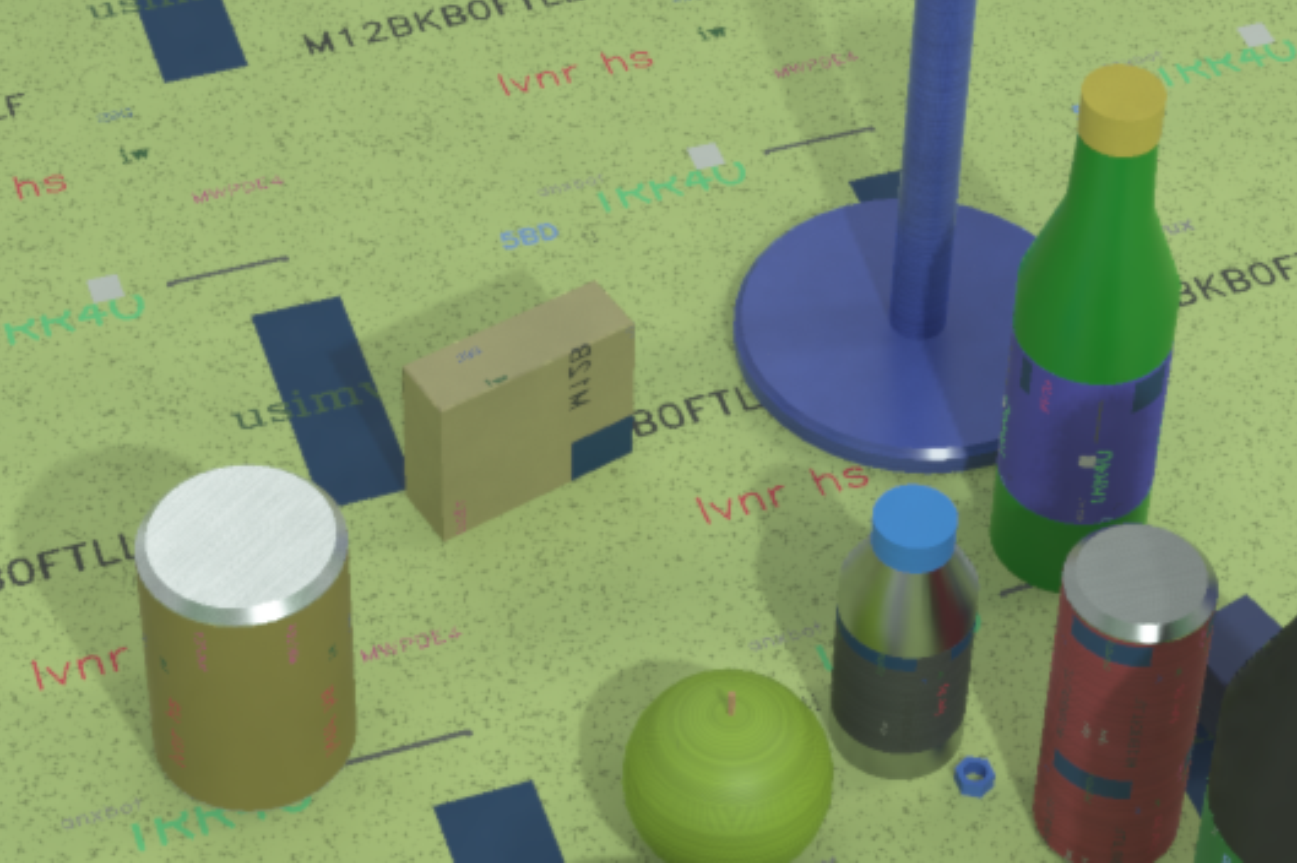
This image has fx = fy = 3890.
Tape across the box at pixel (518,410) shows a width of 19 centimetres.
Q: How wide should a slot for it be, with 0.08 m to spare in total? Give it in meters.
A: 0.27
